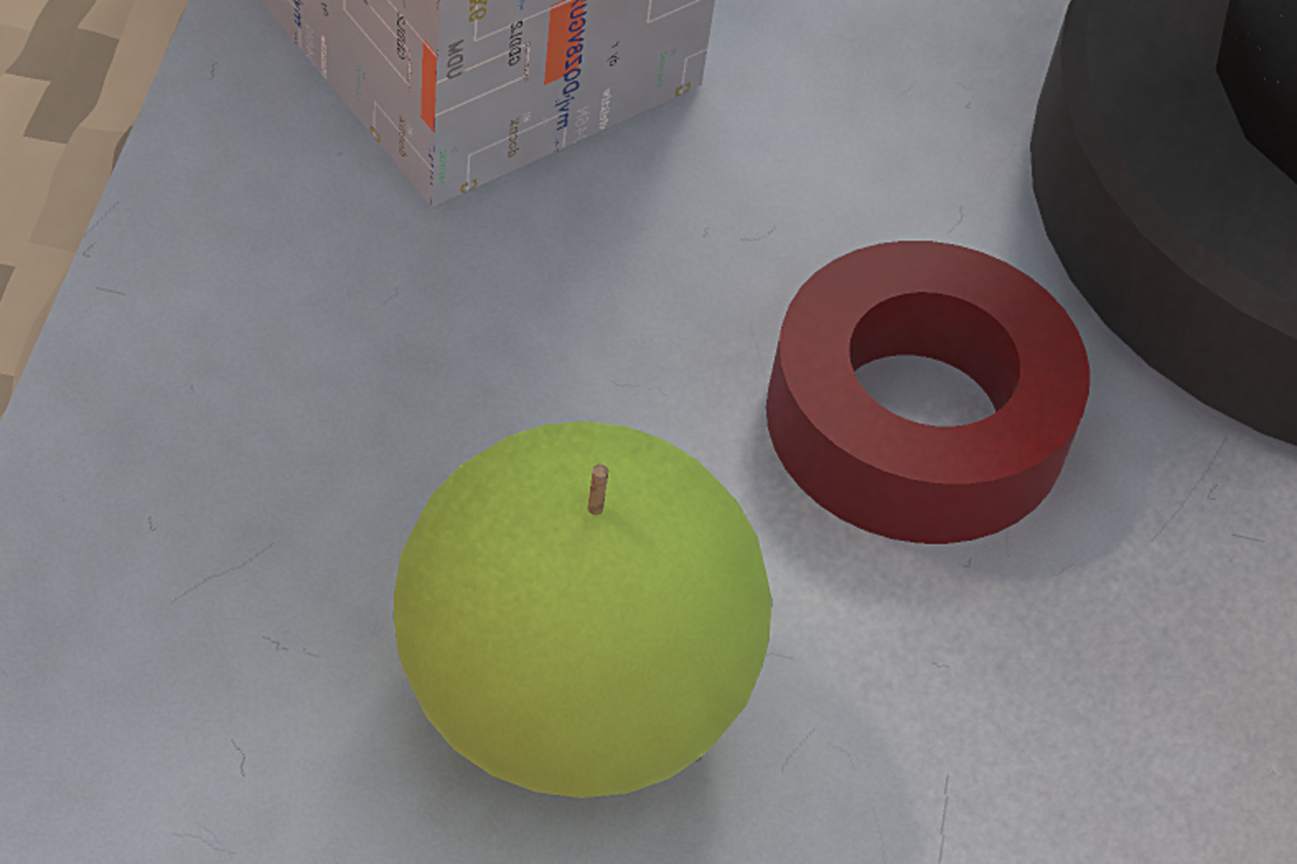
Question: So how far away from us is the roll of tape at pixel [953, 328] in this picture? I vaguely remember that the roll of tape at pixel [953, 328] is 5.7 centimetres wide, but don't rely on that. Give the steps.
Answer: Physical size ≈ 5.7 cm
Opposite edges: (777, 346), (1073, 437)
Apparent size = √((1073 - 777)² + (437 - 346)²) = 310 px
Focal length ≈ 2500 px
Distance = focal length · physical size / apparent size = 2500 · 5.7 / 310 = 46.0 cm
